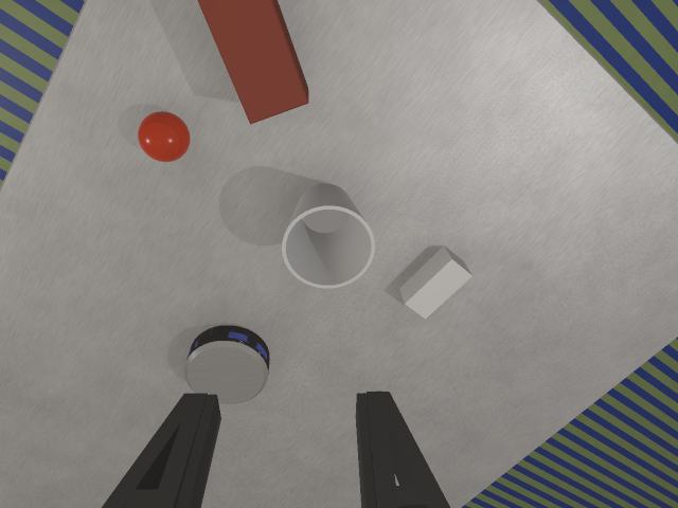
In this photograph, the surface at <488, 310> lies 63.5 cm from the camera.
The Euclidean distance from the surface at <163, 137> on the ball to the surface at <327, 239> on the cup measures 20.6 cm.
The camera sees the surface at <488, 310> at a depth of 63.5 cm.
